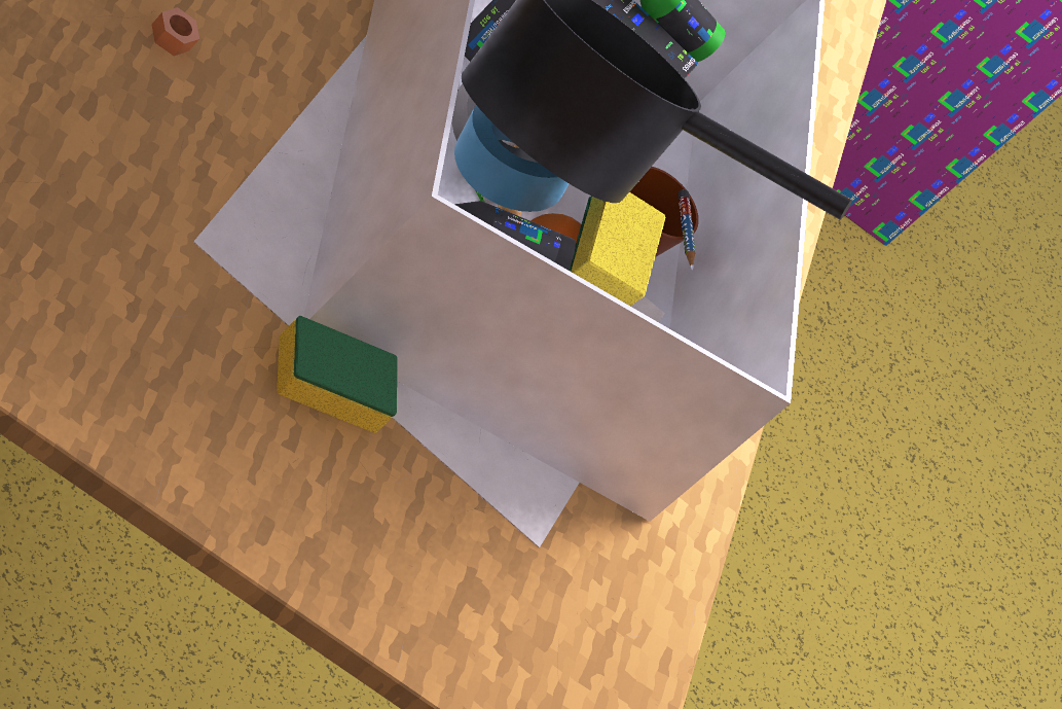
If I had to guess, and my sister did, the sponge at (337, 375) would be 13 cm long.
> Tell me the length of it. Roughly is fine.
12 cm
